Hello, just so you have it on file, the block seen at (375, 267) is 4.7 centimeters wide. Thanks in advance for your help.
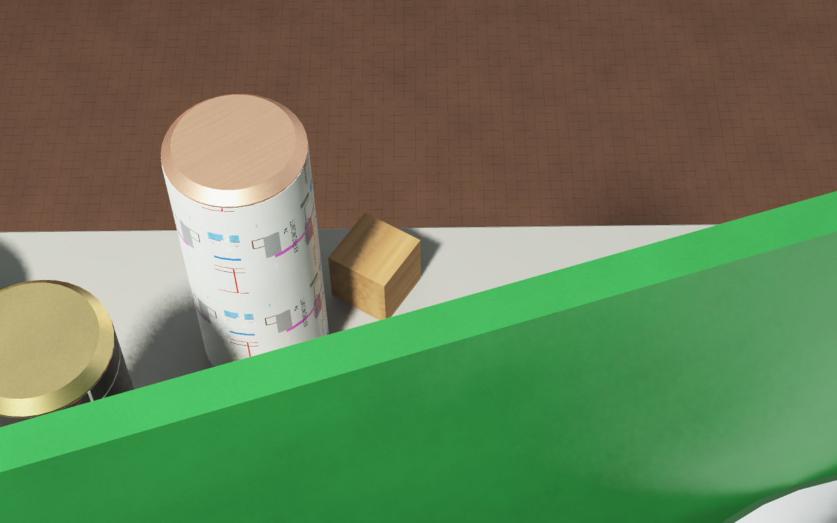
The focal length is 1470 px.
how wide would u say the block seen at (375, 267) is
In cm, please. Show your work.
True span = 4.7 cm (given)
Answer: 4.7 cm
